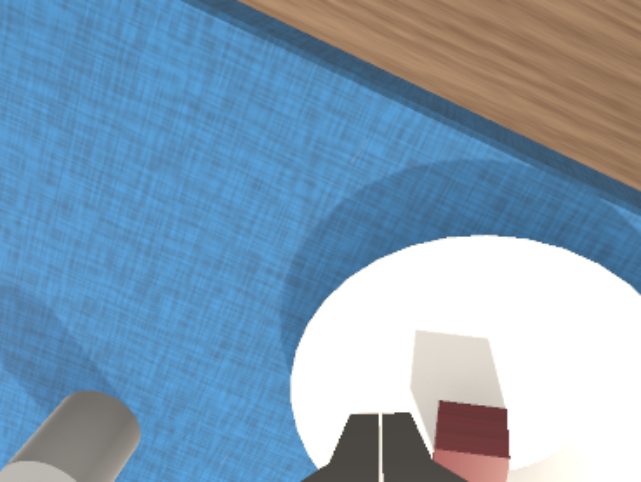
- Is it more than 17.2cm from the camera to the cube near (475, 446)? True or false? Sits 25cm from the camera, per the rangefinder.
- True.
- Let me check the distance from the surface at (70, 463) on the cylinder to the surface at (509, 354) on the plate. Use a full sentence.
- The surface at (70, 463) on the cylinder and the surface at (509, 354) on the plate are 18.5cm apart.
